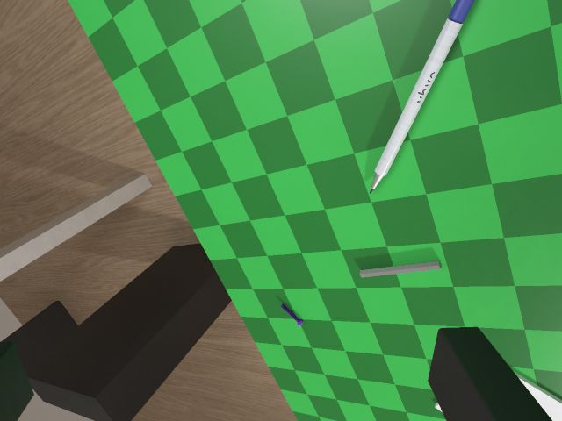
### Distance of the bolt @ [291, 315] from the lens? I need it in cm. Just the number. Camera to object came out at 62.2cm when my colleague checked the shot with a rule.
62.2

